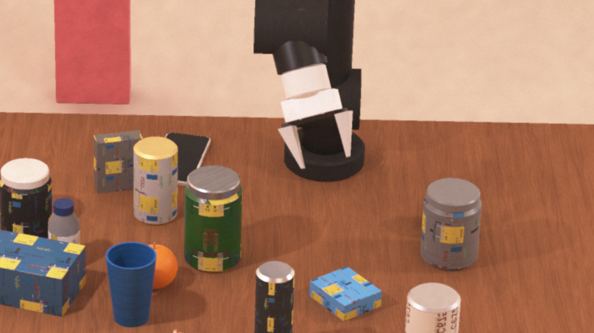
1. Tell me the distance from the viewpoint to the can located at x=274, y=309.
3.5 m
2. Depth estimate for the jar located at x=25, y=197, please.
3.73 m
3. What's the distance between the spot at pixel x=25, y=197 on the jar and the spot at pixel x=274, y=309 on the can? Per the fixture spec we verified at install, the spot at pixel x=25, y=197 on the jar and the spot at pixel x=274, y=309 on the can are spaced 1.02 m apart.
1.02 m
